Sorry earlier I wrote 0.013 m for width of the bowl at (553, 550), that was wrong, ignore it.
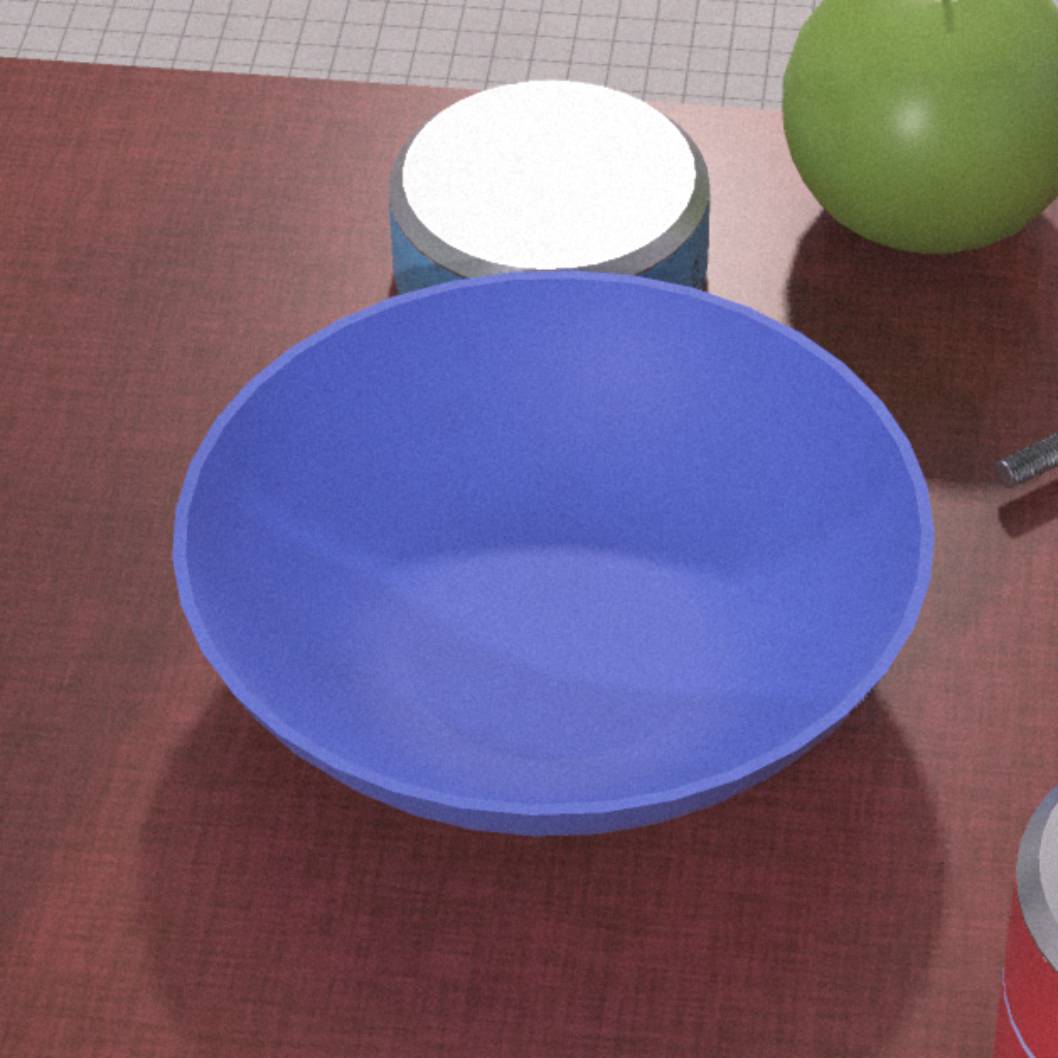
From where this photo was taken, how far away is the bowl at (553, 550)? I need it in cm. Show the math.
Physical size ≈ 17.5 cm
Endpoints: (176, 520), (927, 585)
Apparent size = √((927 - 176)² + (585 - 520)²) = 754 px
Focal length ≈ 3570 px
Distance = focal length · physical size / apparent size = 3570 · 17.5 / 754 = 82.9 cm
